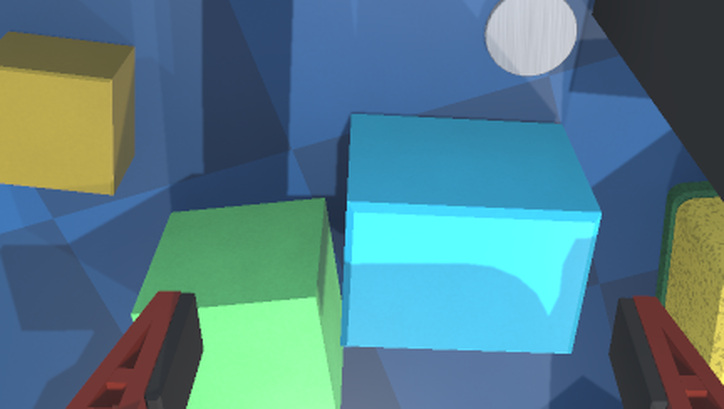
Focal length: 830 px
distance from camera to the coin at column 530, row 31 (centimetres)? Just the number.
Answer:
17
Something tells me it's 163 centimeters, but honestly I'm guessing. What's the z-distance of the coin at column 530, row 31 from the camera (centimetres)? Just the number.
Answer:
17
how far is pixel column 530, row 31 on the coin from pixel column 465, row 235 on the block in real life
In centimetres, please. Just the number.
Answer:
5
